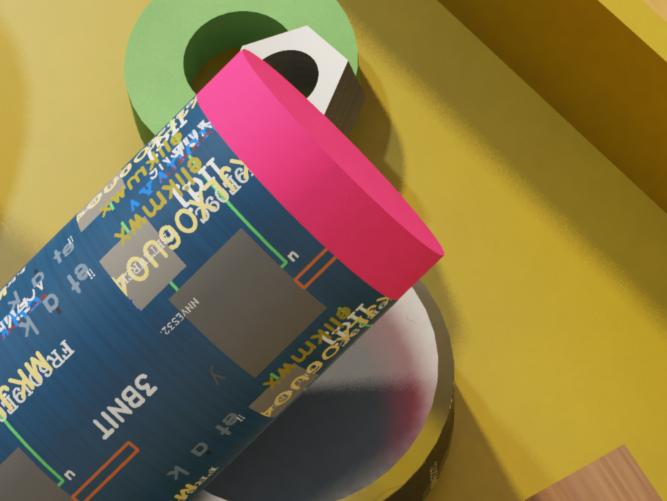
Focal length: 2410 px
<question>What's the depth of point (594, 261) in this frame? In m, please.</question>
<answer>0.654 m</answer>
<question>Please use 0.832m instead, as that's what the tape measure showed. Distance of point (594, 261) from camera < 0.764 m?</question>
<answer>No</answer>
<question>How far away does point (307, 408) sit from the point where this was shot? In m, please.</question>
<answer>0.765 m</answer>
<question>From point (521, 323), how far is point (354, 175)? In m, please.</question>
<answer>0.158 m</answer>
